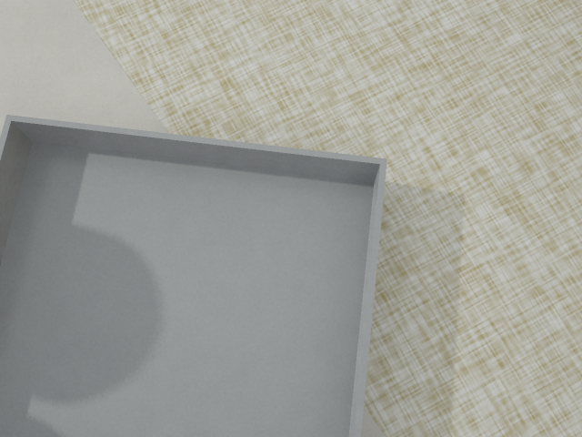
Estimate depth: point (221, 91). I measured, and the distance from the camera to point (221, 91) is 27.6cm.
Measured from the camera, point (221, 91) is 27.6cm away.

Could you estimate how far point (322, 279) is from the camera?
The distance between the lens and point (322, 279) is 25cm.

